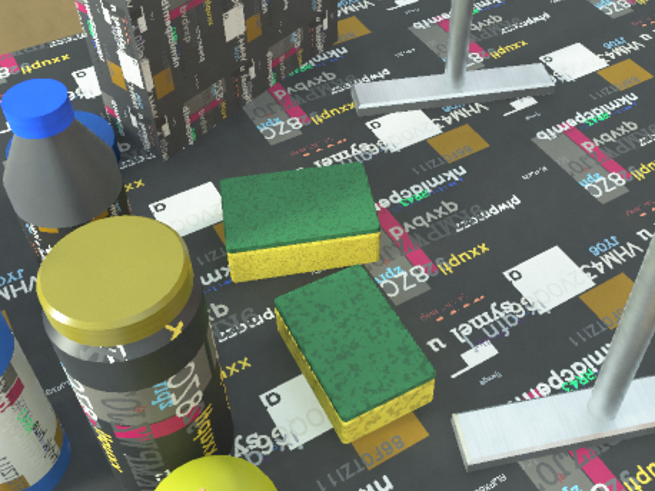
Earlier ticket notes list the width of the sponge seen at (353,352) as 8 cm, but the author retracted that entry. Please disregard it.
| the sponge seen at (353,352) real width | 6 cm |
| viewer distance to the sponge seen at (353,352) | 43 cm |
